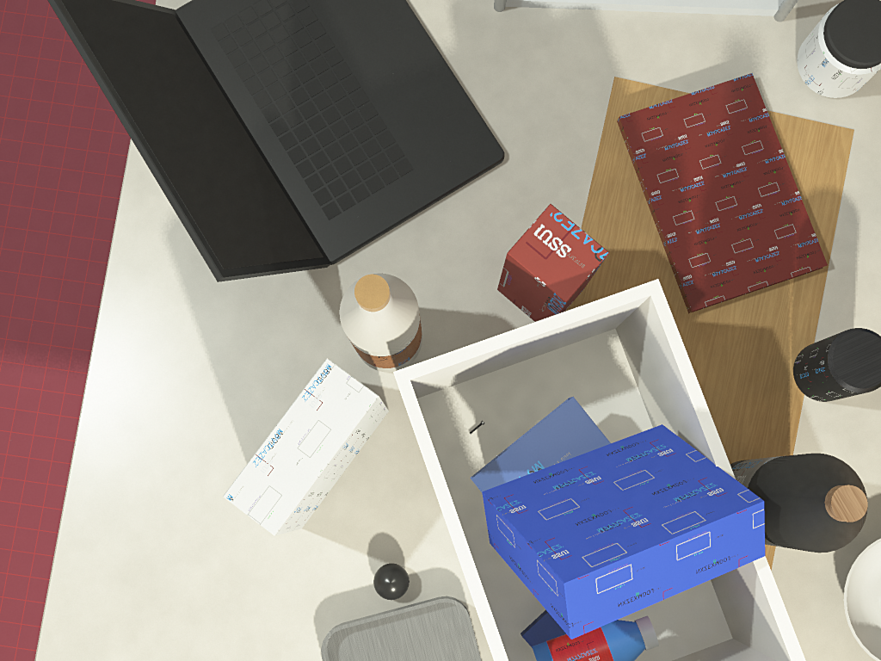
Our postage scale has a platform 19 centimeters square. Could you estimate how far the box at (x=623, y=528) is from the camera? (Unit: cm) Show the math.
Physical size ≈ 21.0 cm
Edges: (514, 571), (731, 477)
Size in the image = √((731 − 514)² + (571 − 477)²) = 236 px
Focal length ≈ 1140 px
Distance from the camera = focal length × physical size ÷ size in the image = 1140 × 21.0 ÷ 236 = 101.4 cm
